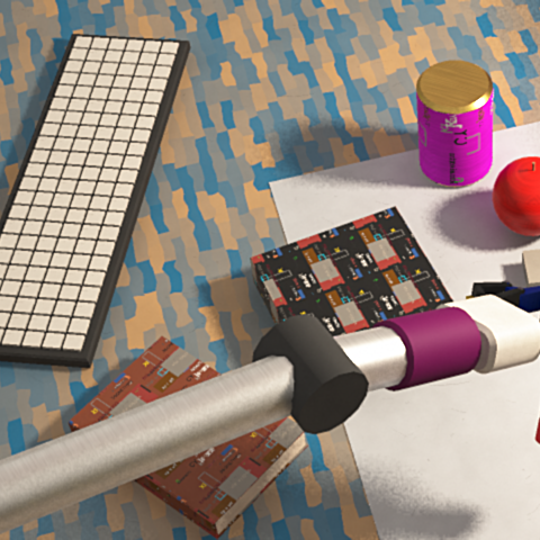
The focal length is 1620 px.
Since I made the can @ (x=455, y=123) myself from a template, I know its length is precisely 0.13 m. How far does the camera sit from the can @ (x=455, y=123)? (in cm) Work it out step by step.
Actual span: about 13.0 cm (given)
Edges: (454, 60), (454, 186)
Apparent span = 186 - 60 = 126 px
Depth = focal length * actual span / apparent span = 1620 * 13.0 / 126 = 167.1 cm
